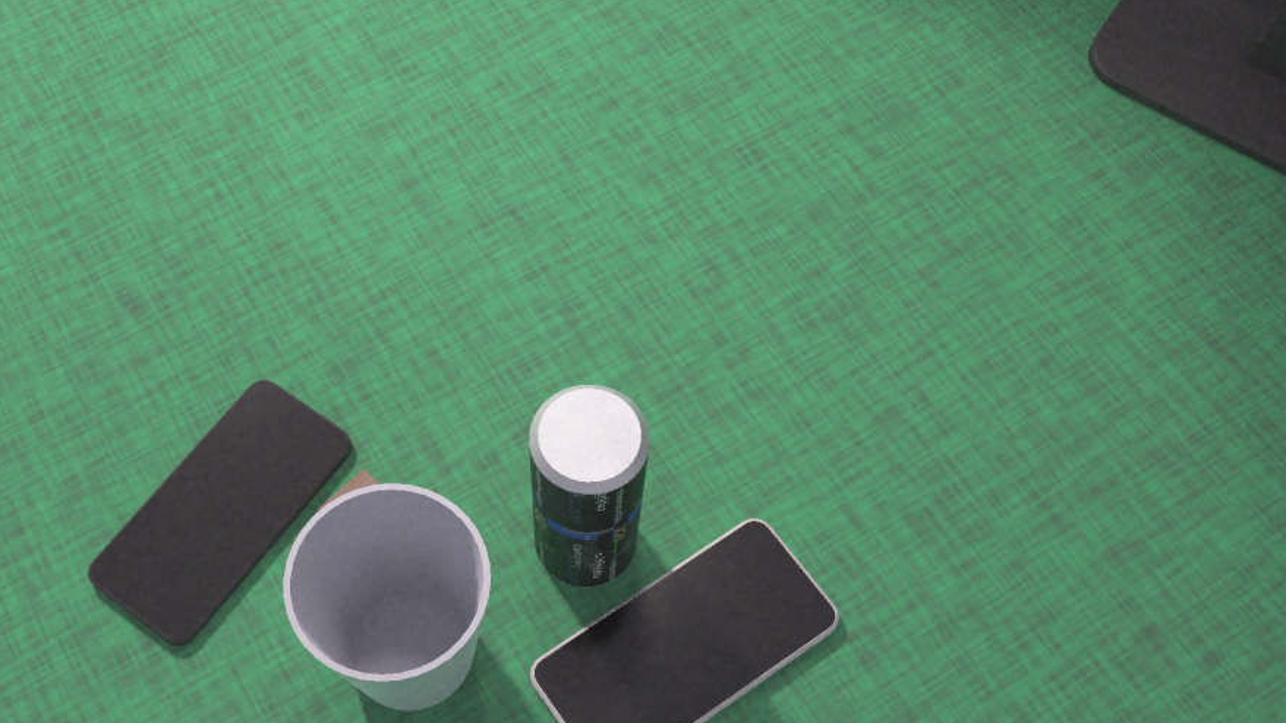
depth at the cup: 71.8cm
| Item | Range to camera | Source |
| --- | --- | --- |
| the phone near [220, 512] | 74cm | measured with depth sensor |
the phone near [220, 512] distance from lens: 74cm
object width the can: 4.9cm
